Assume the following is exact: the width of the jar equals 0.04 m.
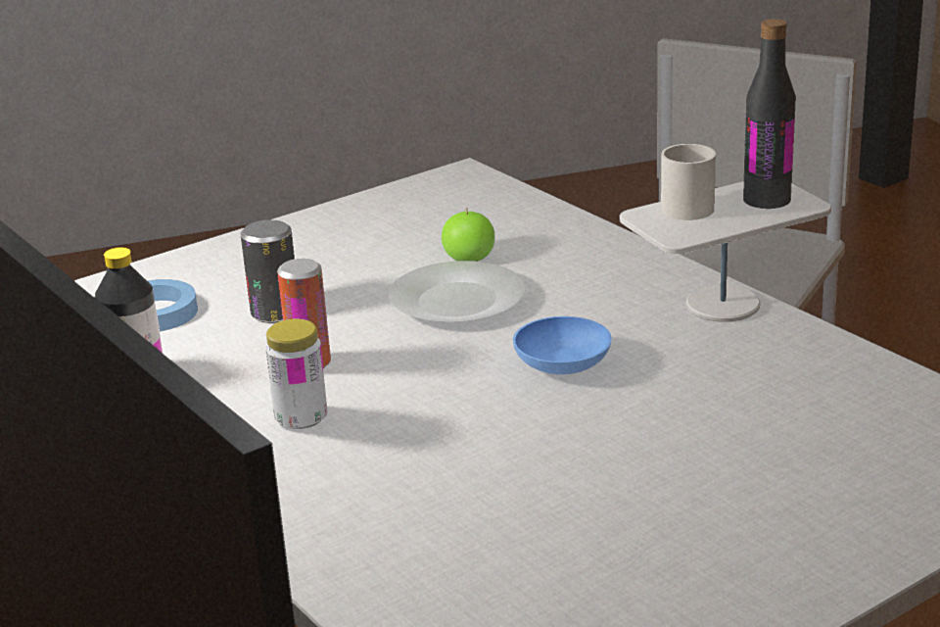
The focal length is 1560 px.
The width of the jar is 0.04 m.
